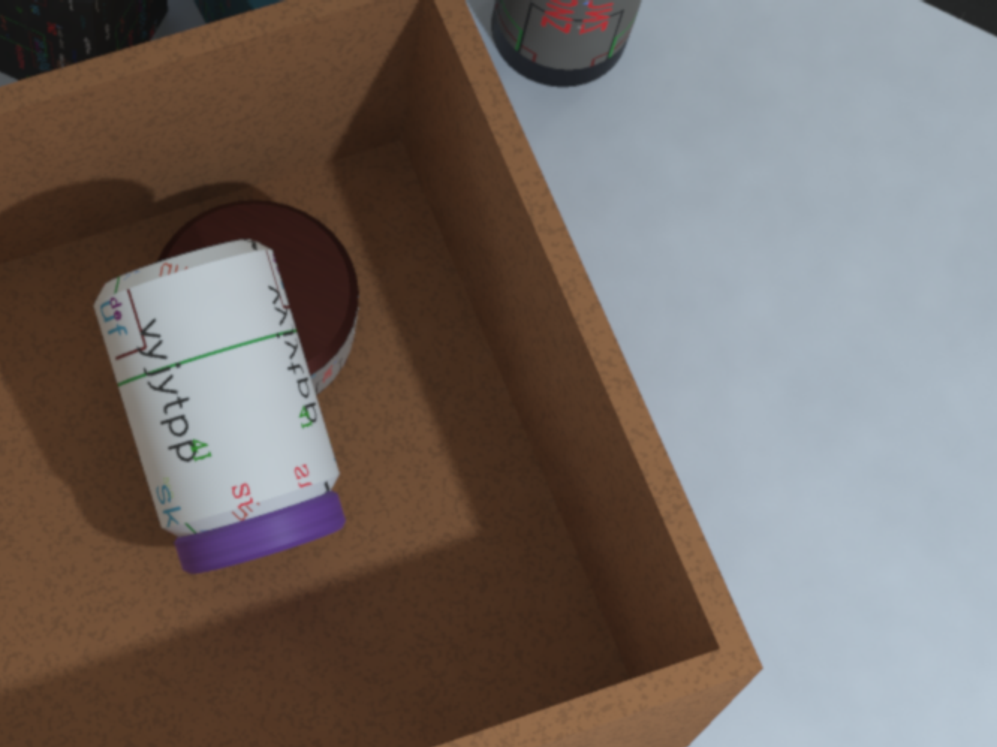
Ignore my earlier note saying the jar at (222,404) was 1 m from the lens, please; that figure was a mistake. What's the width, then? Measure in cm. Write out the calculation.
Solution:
Distance from the camera: about 76.9 cm
Edge pixels: (133, 432), (310, 379)
Apparent size = sqrt((310 - 133)^2 + (432 - 379)^2) = 185 px
Focal length: about 2060 px
Actual size = distance from the camera * apparent size / focal length = 76.9 * 185 / 2060 = 6.9 cm
